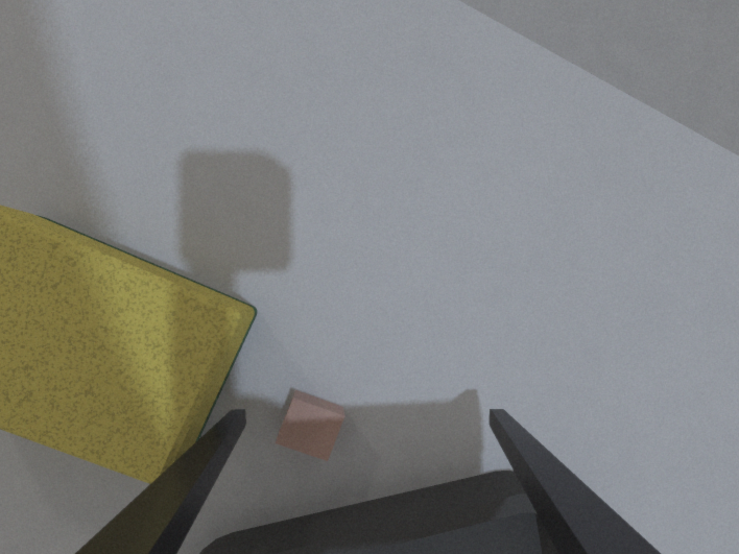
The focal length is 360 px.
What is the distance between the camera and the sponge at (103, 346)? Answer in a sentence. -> Seen from the camera, the sponge at (103, 346) lies at a depth of 11.5cm.
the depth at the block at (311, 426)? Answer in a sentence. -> In camera coordinates, the block at (311, 426) has a depth of 14.5cm.
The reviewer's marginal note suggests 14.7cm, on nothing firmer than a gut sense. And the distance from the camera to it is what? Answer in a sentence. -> The scene depth at the block at (311, 426) is 14.5cm.
